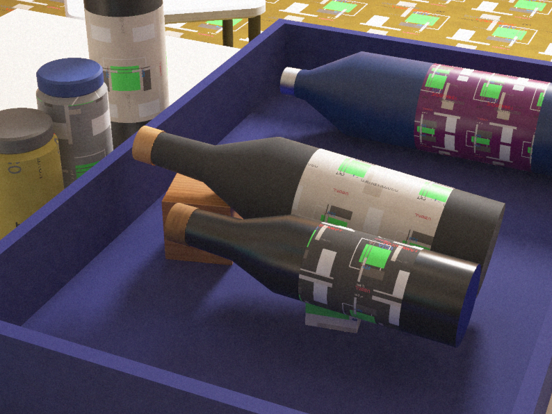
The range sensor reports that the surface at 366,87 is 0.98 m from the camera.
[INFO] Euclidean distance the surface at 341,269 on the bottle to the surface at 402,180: 0.11 m
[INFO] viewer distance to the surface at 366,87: 0.98 m
